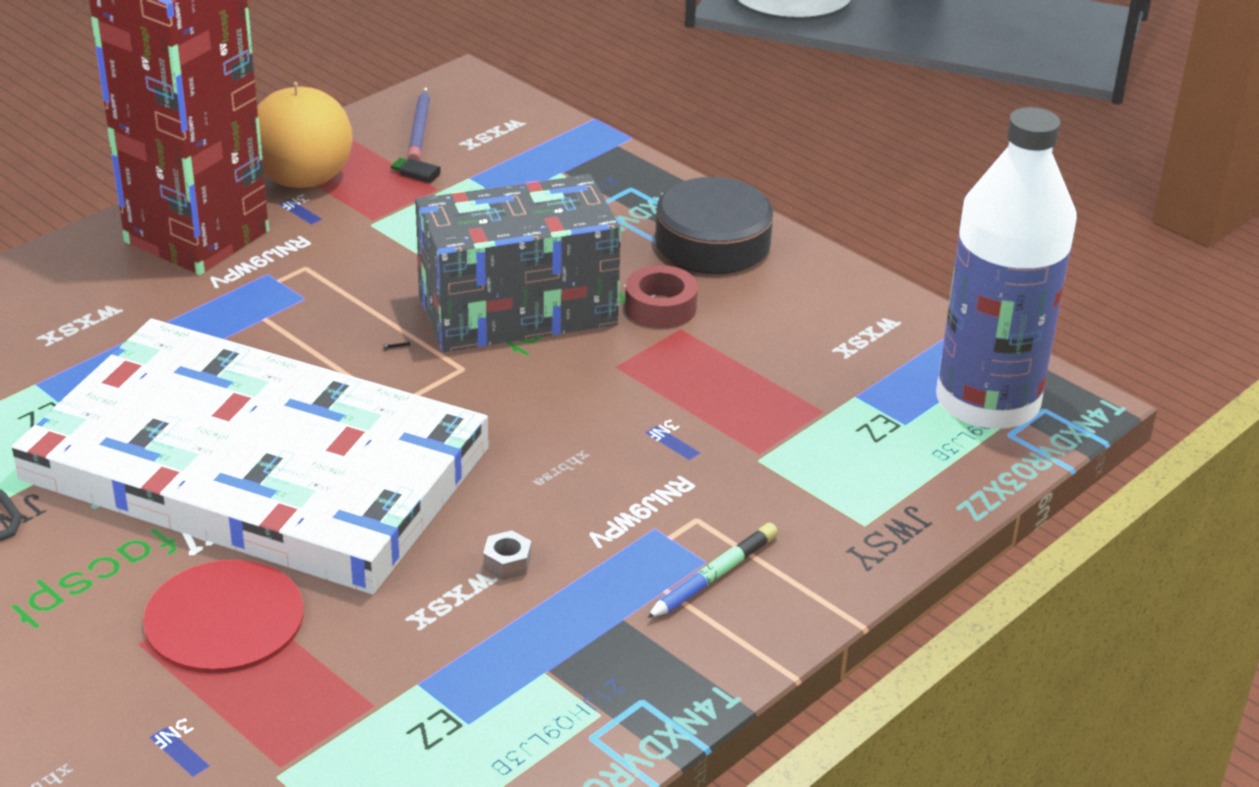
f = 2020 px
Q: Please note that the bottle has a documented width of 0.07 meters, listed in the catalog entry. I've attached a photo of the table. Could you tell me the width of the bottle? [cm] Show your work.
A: Physical size ≈ 7.0 cm (as stated)
No estimate is needed, so the answer is 7.0 cm.
